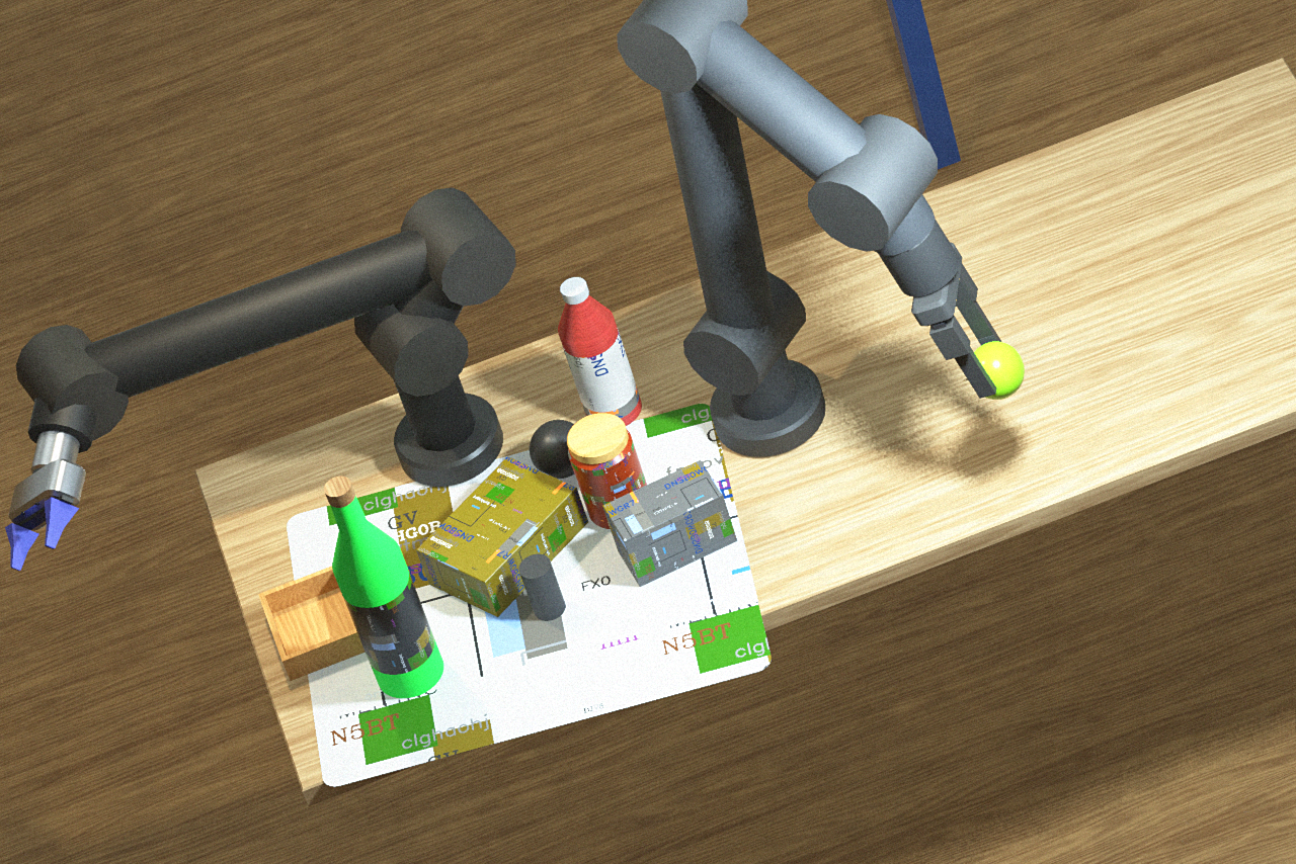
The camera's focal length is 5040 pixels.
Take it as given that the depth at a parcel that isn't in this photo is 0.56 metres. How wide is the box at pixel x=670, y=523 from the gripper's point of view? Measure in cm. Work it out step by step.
Distance: about 551.3 cm
Edges: (616, 548), (723, 498)
Size in the image = sqrt((723 - 616)^2 + (548 - 498)^2) = 118 px
True size = distance * size in the image / focal length = 551.3 * 118 / 5040 = 12.9 cm
